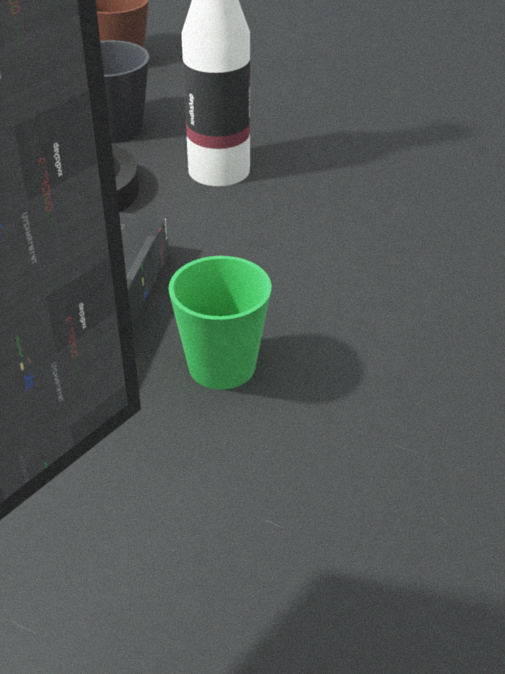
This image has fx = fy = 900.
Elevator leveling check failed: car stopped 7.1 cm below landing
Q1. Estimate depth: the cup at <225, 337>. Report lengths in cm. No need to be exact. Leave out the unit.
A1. 61

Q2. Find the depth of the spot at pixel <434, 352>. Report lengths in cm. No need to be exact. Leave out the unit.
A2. 68

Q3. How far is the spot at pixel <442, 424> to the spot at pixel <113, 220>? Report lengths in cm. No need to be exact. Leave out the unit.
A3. 33

